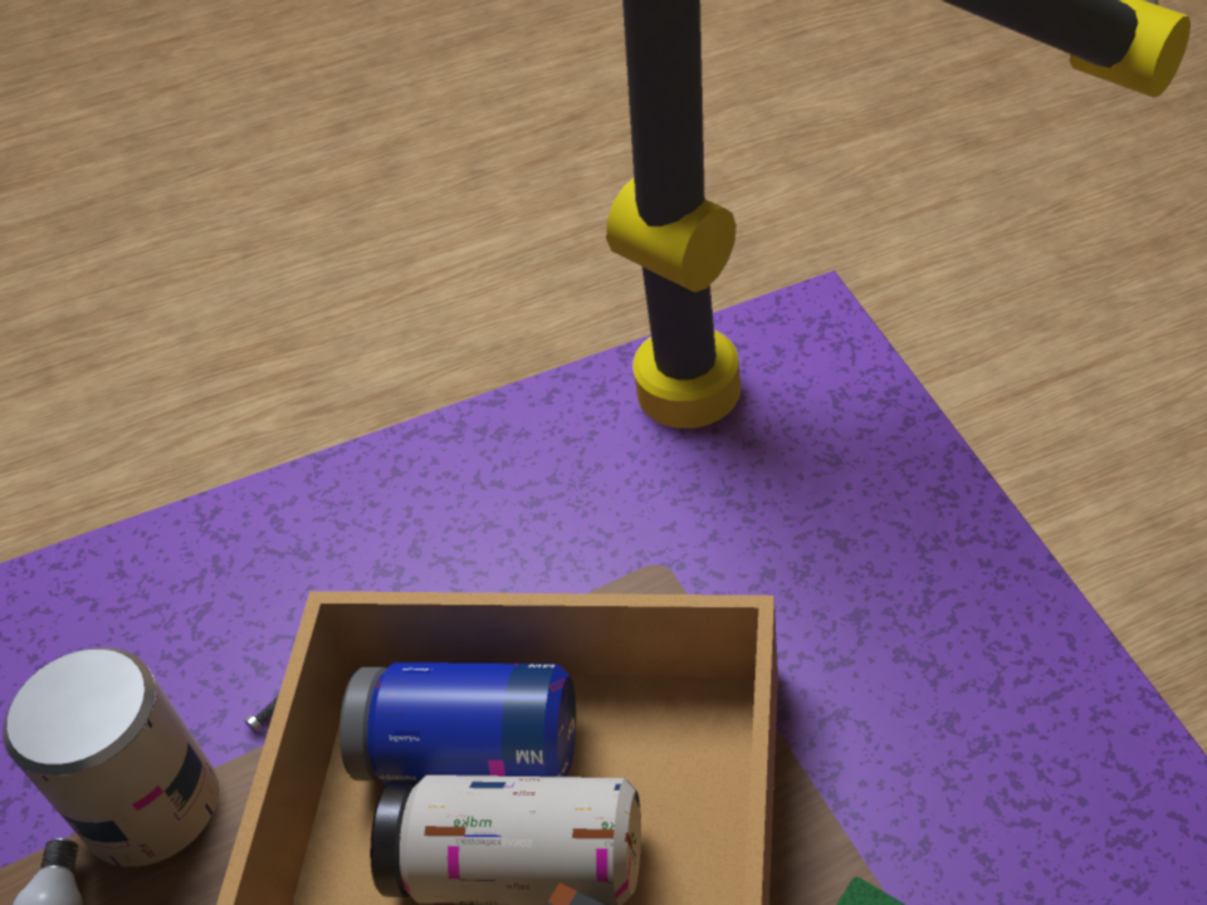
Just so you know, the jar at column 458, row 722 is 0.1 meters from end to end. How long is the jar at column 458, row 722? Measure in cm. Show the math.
Real size ≈ 10.0 cm, as given
Answer: 10.0 cm
